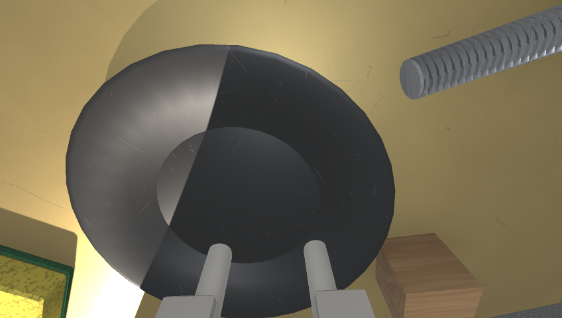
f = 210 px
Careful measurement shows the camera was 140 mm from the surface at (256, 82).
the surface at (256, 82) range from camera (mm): 140
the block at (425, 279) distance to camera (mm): 175
